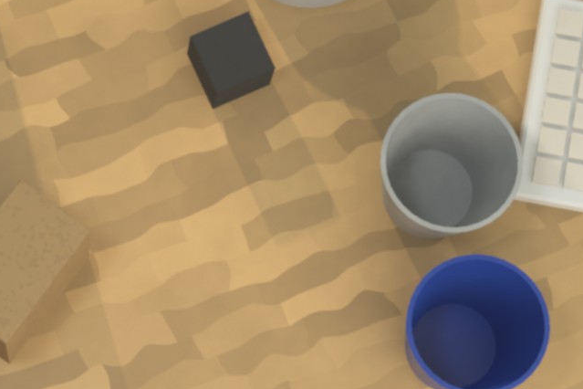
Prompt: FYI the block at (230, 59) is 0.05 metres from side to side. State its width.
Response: 0.05 metres.

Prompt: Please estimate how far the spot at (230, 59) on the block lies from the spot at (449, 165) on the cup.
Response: 0.17 metres.

